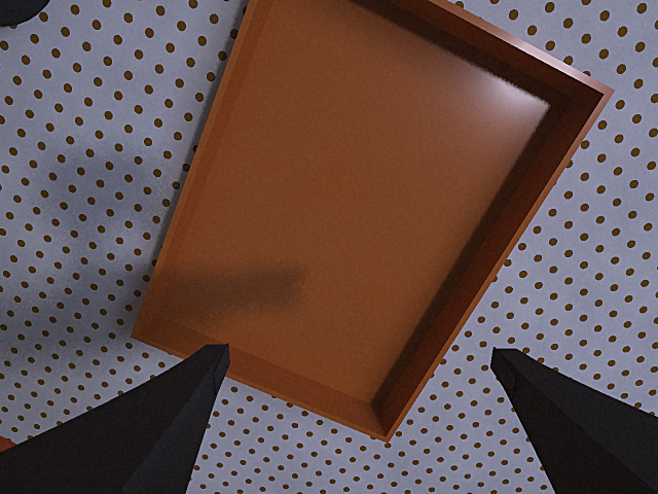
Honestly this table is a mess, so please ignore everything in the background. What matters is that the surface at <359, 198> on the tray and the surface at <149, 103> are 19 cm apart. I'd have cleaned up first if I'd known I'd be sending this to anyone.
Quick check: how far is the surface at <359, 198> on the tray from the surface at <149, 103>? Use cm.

The Euclidean distance from the surface at <359, 198> on the tray to the surface at <149, 103> measures 19 cm.

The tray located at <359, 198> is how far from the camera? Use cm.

In camera coordinates, the tray located at <359, 198> has a depth of 34 cm.

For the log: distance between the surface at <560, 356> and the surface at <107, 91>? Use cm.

Straight-line distance, the surface at <560, 356> to the surface at <107, 91>: 47 cm.

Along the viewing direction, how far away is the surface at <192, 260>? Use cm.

The scene depth at the surface at <192, 260> is 36 cm.

